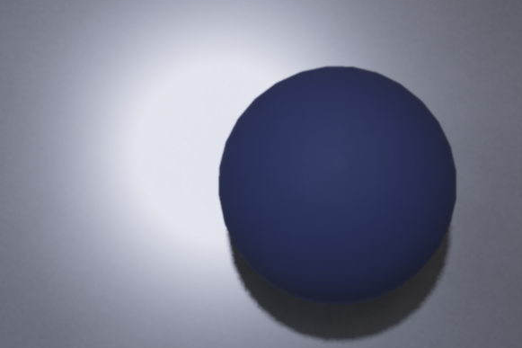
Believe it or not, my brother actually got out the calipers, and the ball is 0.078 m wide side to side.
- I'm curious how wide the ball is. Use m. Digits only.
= 0.078
